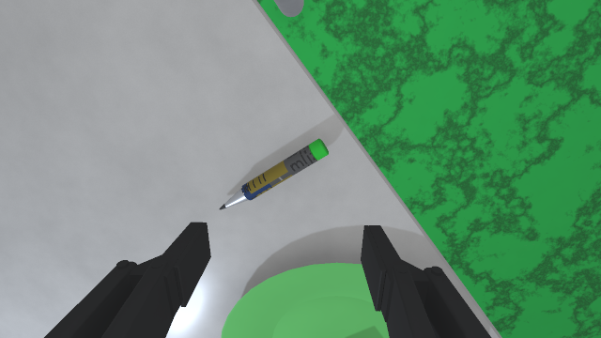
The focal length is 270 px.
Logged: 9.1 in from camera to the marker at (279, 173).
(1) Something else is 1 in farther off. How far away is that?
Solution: 10.1 in.
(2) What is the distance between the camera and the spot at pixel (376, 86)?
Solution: 41 in.
